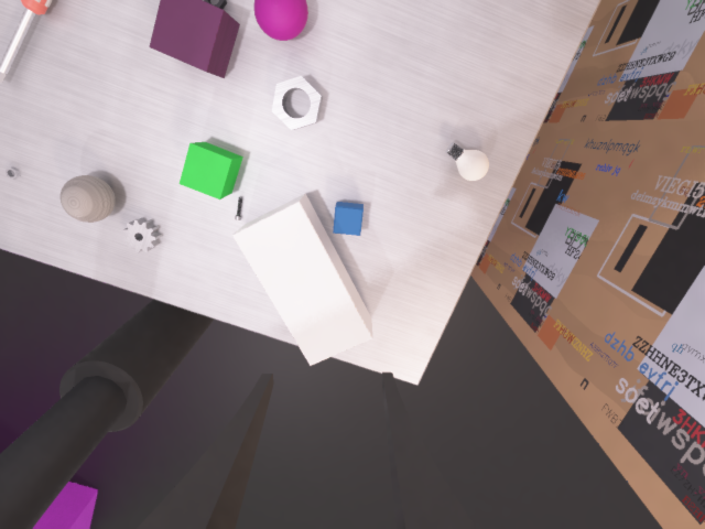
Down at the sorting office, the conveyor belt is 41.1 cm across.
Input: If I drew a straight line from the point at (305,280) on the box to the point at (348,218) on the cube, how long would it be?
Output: About 6.8 cm apart.
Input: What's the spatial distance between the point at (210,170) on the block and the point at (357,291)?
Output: 18.1 cm
